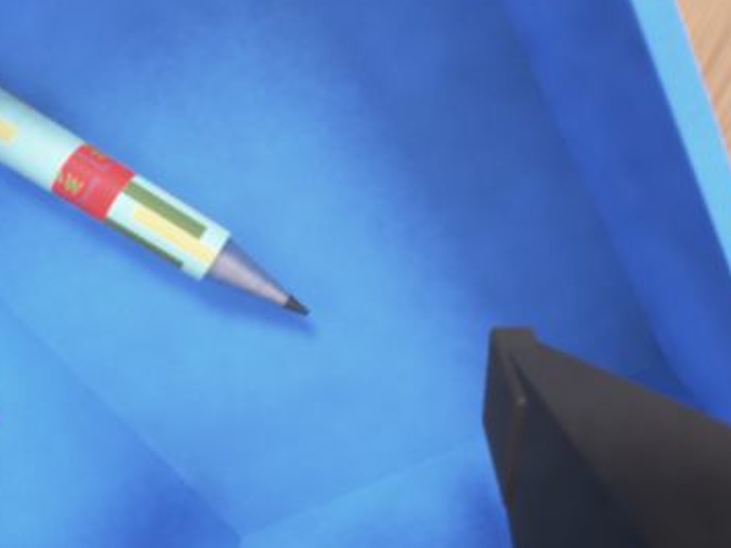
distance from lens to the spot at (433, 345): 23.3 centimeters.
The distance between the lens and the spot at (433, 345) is 23.3 centimeters.
